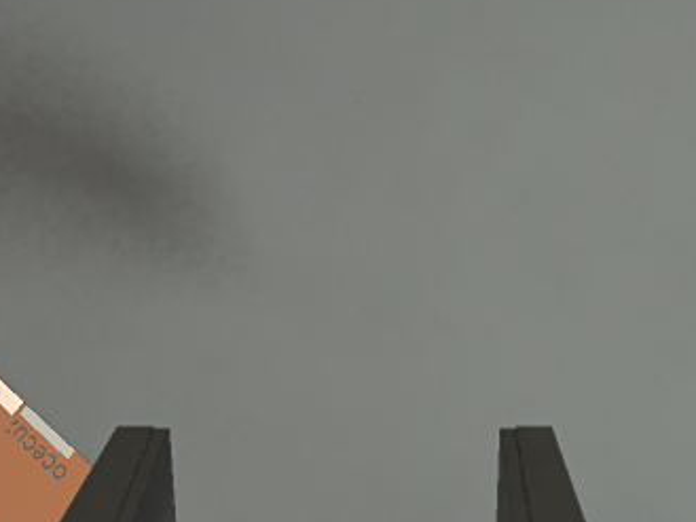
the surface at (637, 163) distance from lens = 228 mm
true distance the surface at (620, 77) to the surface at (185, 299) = 105 mm
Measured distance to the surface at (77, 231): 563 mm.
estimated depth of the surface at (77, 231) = 563 mm
